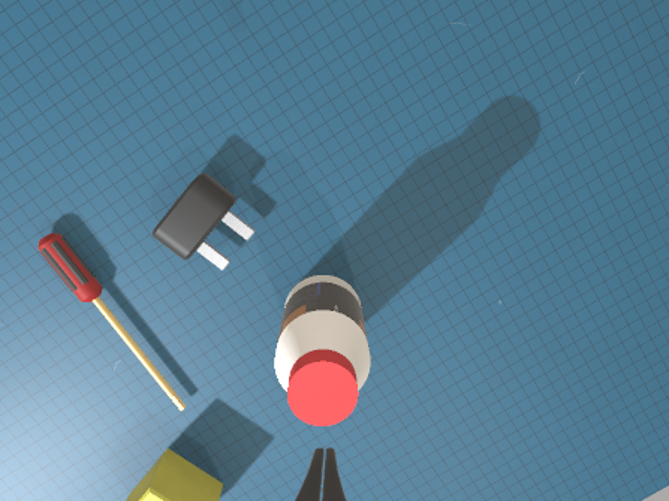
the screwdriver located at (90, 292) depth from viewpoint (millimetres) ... 335
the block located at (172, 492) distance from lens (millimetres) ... 342
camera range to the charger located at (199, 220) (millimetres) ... 315
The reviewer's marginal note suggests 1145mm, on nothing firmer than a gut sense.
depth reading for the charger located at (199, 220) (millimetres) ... 315
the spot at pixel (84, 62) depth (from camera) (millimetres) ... 319
